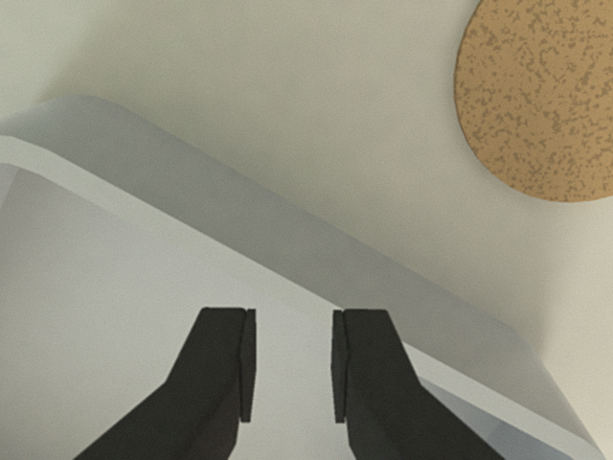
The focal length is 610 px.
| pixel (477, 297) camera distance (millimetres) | 239 |
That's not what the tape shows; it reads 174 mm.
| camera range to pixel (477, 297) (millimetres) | 174 |
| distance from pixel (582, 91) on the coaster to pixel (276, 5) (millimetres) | 78 |
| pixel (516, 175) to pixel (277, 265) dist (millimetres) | 74 |
